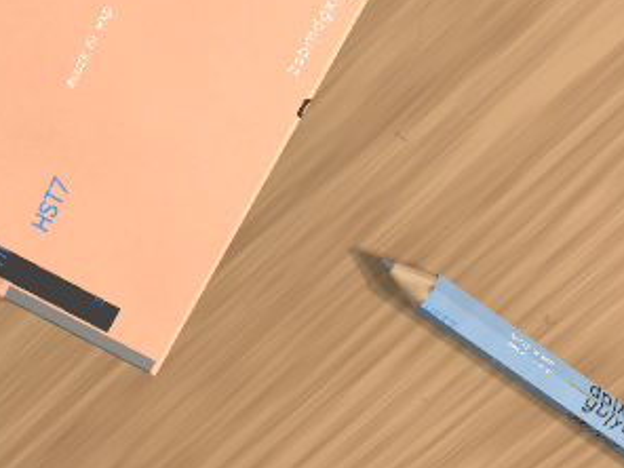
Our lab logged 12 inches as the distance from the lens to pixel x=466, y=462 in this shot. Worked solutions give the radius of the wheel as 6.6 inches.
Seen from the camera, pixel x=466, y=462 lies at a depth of 12 inches.
